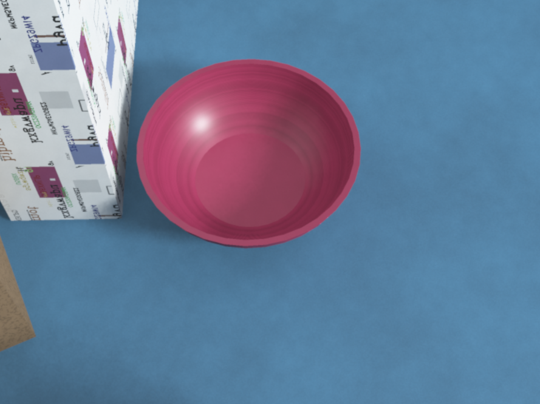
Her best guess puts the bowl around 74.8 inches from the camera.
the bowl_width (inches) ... 4.1
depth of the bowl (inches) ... 17.4
